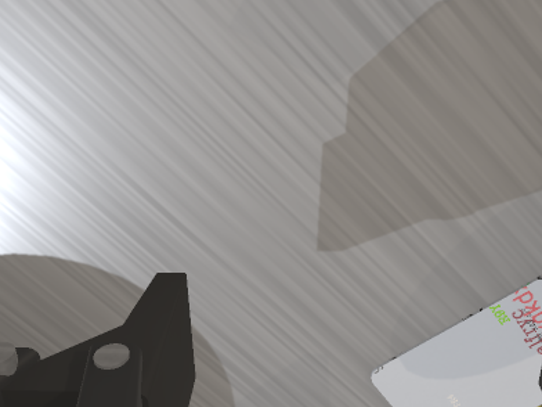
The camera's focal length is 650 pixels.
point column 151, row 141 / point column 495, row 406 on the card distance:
0.098 metres
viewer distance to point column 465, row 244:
0.133 metres
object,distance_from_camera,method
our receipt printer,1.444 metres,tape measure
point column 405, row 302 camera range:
0.139 metres
